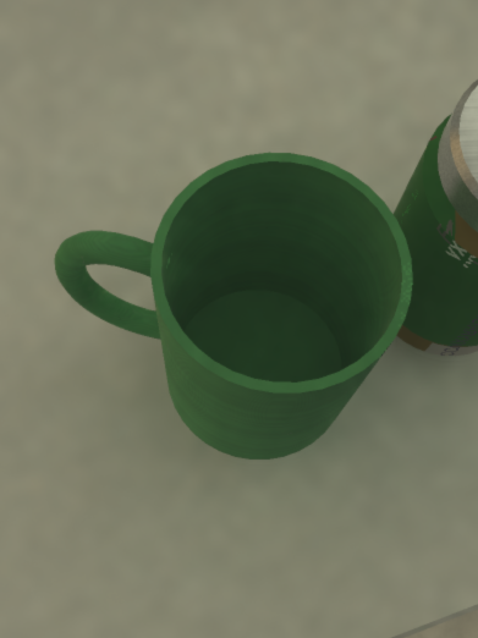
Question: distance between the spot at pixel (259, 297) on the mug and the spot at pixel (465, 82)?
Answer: 14.8 centimetres.

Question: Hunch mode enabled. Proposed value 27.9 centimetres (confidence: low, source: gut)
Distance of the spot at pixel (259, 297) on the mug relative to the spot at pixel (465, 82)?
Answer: 14.8 centimetres.

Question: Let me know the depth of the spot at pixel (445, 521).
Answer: 26.5 centimetres.

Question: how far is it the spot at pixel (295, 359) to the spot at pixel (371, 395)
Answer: 3.4 centimetres.

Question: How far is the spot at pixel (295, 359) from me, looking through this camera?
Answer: 28.3 centimetres.

